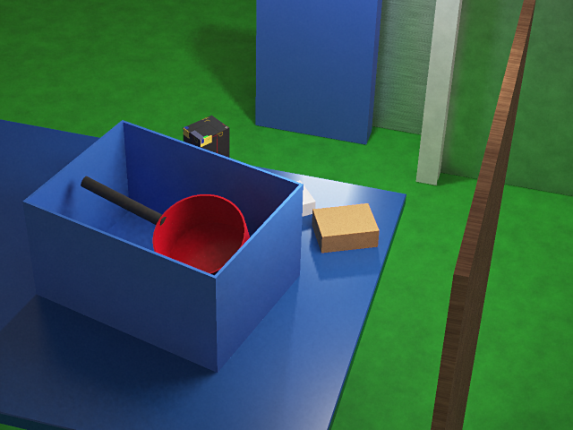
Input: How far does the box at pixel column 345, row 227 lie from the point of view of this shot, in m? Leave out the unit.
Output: 2.32
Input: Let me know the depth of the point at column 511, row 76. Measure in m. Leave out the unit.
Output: 1.9
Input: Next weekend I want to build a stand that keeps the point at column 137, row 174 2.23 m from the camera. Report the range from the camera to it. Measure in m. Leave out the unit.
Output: 2.33
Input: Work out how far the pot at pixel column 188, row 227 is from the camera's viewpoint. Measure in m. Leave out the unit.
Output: 2.2
